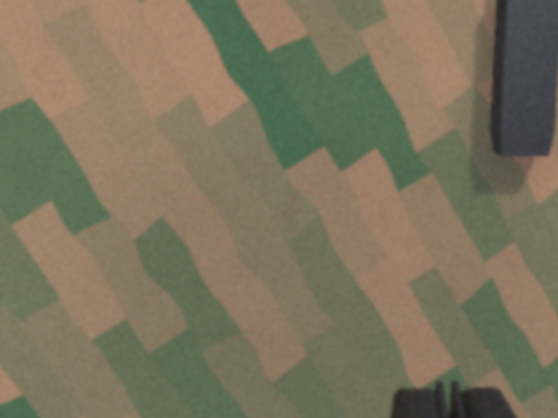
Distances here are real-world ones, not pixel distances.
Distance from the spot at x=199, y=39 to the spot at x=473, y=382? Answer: About 4.3 inches.
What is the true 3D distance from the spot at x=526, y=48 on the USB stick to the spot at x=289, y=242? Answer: Estimated: 2.8 inches.
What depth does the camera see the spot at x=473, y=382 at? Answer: Its depth is about 10.1 inches.
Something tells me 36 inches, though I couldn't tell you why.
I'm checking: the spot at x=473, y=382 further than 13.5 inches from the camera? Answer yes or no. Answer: No.
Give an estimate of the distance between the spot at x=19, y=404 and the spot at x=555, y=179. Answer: approx 5.4 inches
